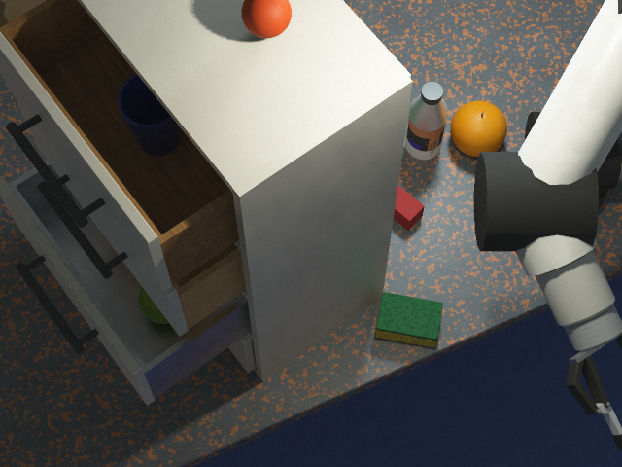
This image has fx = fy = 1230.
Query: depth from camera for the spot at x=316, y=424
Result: ~92.6 in.
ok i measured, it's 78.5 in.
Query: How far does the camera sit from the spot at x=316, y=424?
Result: 78.5 in.
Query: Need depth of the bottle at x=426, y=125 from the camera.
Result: ~58 in.
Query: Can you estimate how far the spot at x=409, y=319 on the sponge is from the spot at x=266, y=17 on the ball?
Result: ~21 in.
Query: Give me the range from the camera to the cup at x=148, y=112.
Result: ~44.9 in.
